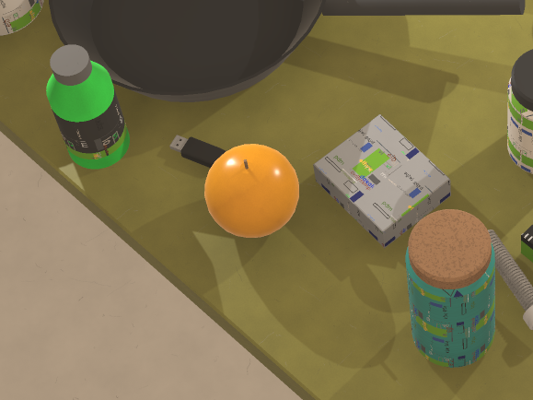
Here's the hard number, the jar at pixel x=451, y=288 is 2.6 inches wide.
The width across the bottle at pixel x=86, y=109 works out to 2.1 inches.
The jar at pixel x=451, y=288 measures 2.6 inches across.
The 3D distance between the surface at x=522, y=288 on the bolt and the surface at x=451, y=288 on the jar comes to 5.6 inches.
